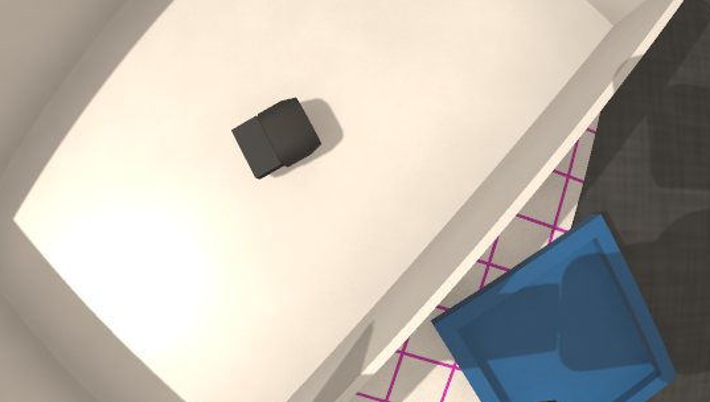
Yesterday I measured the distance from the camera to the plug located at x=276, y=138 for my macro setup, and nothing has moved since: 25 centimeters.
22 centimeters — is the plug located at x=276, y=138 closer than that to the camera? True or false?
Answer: false
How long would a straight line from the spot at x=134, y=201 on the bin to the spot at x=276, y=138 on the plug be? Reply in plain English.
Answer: It comes to 10 centimeters.
